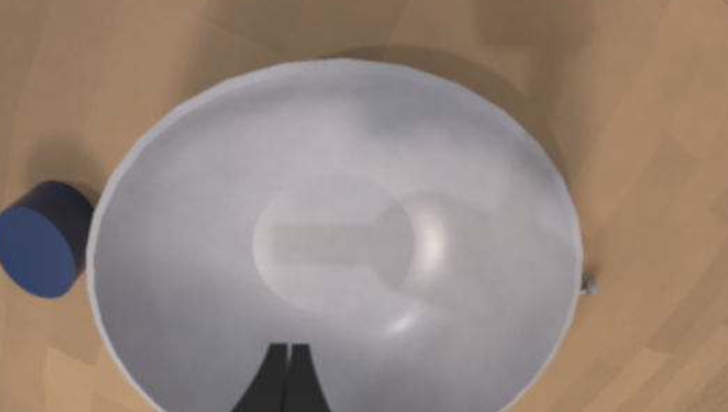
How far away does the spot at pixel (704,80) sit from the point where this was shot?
~19 cm
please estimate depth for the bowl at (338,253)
~20.9 cm
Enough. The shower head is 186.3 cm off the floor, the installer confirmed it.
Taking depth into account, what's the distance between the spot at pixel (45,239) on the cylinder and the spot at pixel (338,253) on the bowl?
~13.8 cm
